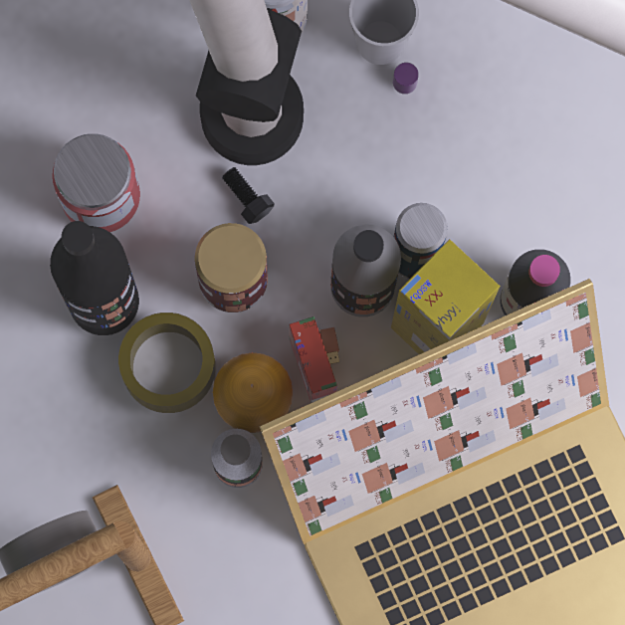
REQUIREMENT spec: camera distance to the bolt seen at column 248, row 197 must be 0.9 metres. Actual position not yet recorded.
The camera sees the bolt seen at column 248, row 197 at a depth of 2.4 metres.
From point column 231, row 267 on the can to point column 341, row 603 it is 0.4 metres.
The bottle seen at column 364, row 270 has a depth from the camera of 2.2 metres.
